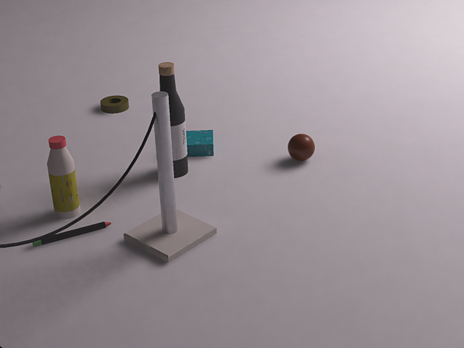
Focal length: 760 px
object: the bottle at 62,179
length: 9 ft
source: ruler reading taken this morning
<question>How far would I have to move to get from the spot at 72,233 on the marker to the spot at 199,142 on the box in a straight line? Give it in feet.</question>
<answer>1.3 ft</answer>
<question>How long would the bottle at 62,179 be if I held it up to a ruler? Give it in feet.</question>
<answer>I think there's been a mix-up: it looks like 0.5 ft, not 9 ft.</answer>
